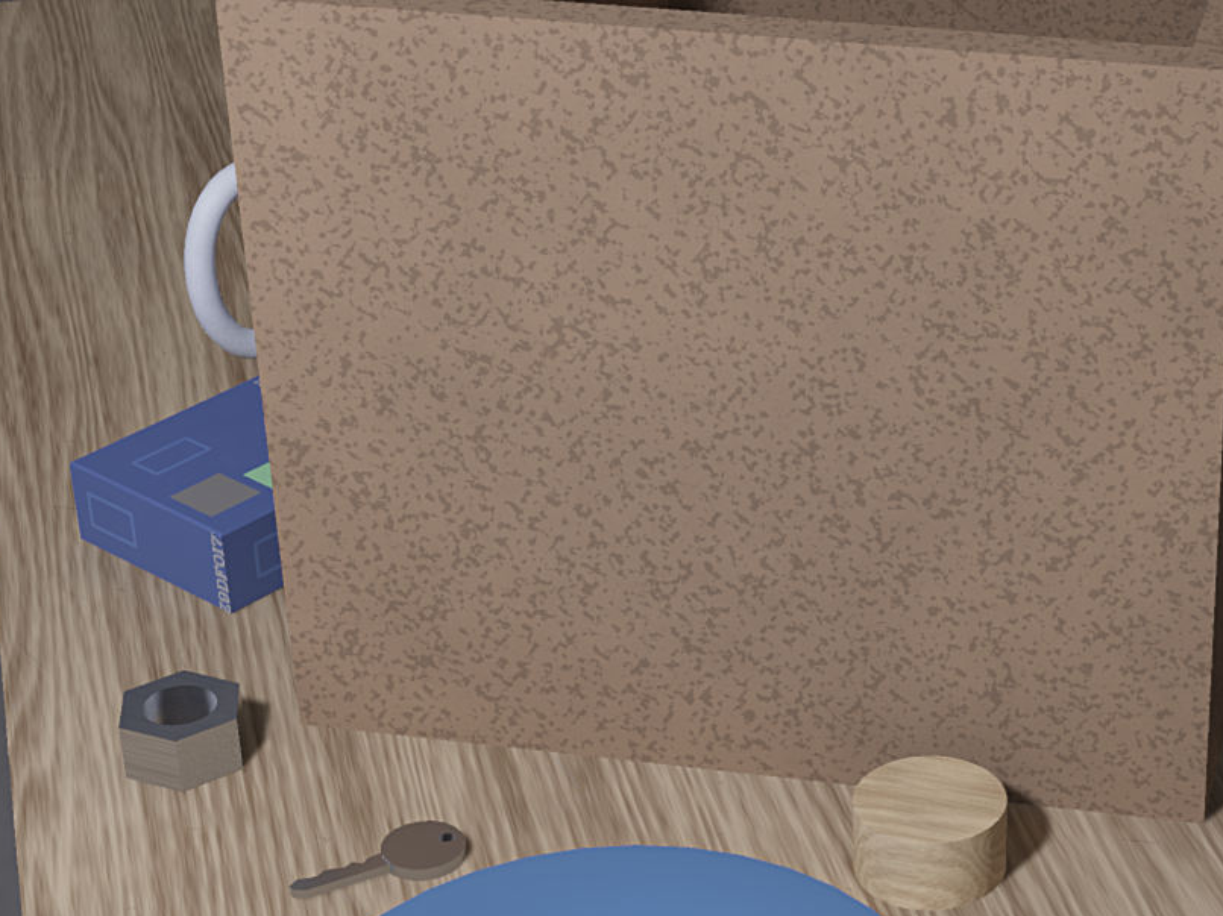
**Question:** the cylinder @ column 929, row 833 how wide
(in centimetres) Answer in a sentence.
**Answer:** In reality, the cylinder @ column 929, row 833 is 4 centimeters wide.

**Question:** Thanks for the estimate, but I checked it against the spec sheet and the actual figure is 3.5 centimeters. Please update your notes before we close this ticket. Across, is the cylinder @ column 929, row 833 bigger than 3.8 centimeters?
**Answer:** No.

